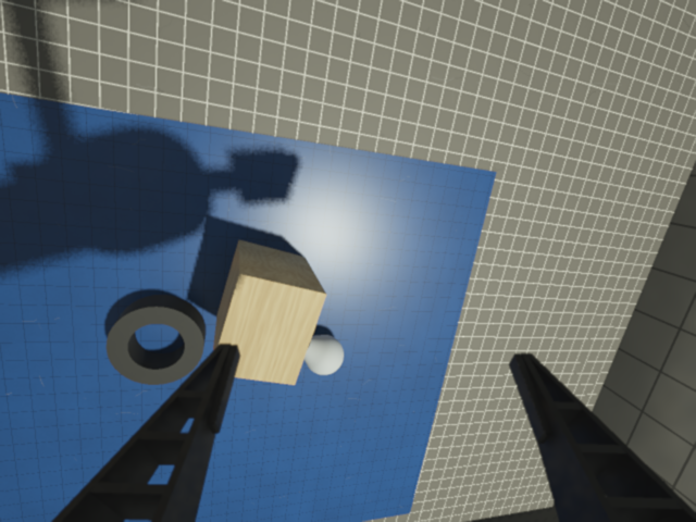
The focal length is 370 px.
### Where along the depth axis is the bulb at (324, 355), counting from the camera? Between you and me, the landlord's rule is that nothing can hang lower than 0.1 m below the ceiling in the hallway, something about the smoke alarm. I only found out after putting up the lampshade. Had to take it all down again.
0.254 m.

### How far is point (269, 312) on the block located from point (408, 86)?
0.17 m.

